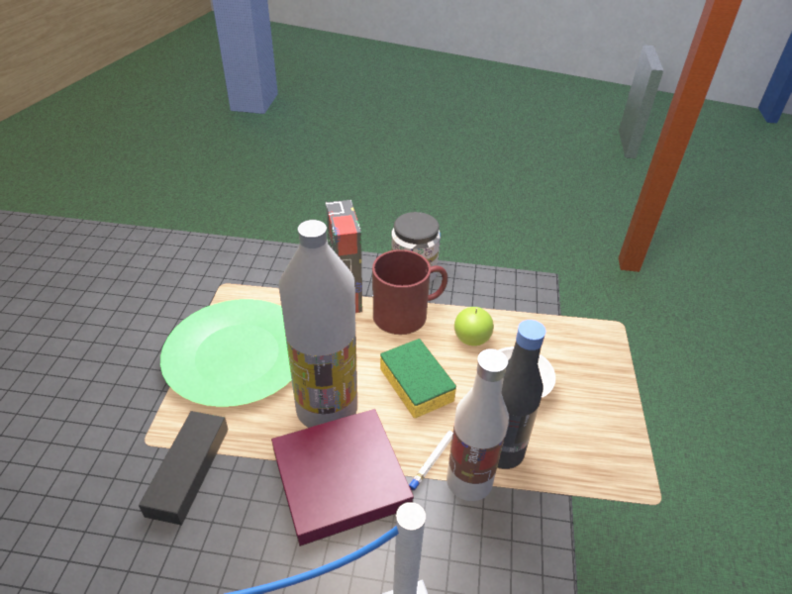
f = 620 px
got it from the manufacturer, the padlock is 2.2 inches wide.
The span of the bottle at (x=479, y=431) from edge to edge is 2 inches.
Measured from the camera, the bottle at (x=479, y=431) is 27 inches away.
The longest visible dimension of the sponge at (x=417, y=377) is 4 inches.
